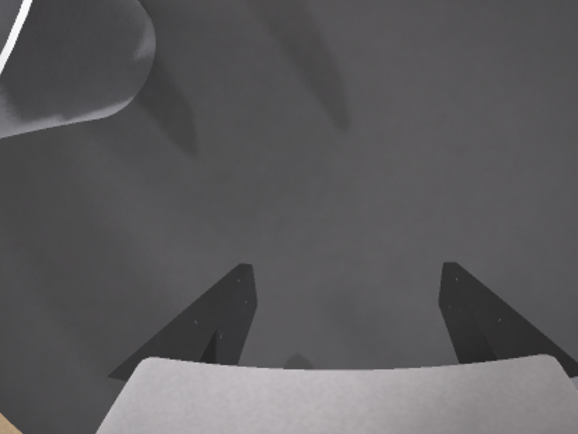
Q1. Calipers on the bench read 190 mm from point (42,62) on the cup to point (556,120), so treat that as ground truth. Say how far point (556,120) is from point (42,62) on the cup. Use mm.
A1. 190 mm

